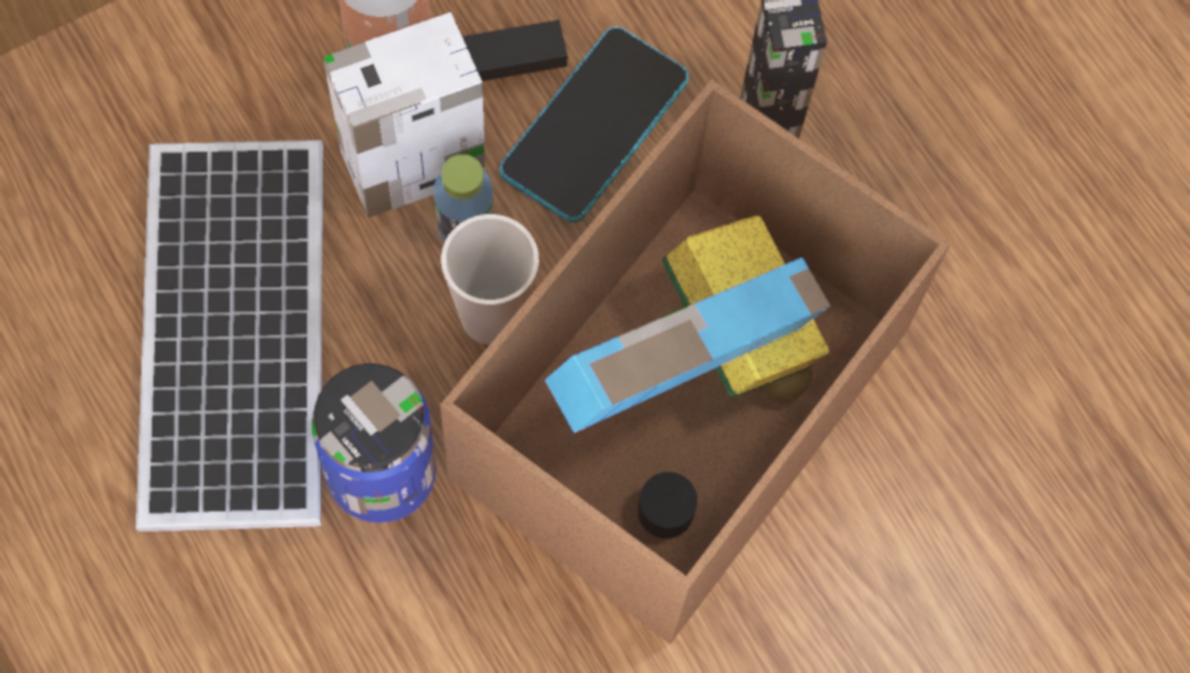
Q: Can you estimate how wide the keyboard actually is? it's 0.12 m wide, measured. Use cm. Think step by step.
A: Actual size = 12.0 cm (your figure)
No estimate is needed, so the answer is 12.0 cm.
